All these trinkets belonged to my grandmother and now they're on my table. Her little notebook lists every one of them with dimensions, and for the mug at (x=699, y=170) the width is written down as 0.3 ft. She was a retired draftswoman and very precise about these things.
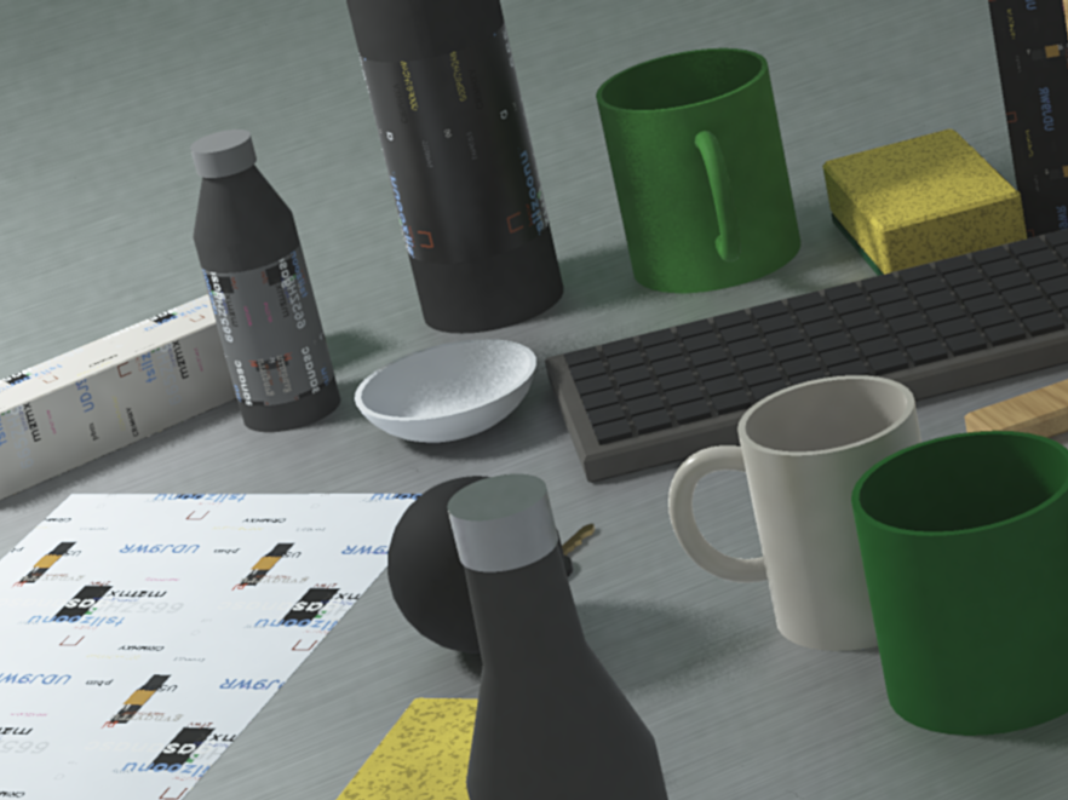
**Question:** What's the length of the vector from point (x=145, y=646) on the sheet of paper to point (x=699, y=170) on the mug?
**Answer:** 1.4 ft

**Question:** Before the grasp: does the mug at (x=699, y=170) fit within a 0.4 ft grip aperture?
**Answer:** Yes

